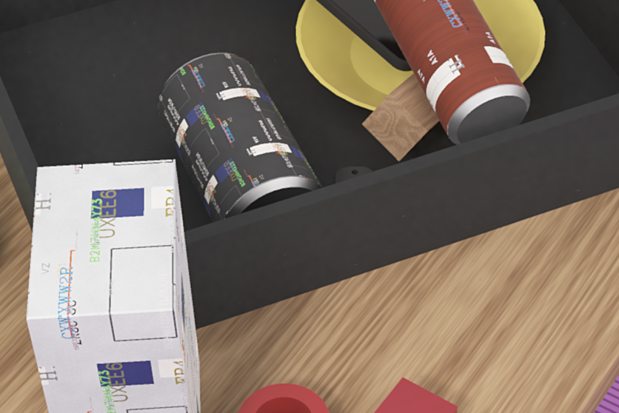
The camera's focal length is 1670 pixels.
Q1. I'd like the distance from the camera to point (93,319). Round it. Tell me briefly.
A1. I'd estimate 76 cm.

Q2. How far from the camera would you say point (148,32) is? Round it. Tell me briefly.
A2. Its depth is about 113 cm.

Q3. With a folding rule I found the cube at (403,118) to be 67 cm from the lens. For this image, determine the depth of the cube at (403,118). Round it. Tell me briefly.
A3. You said it's 67 cm.

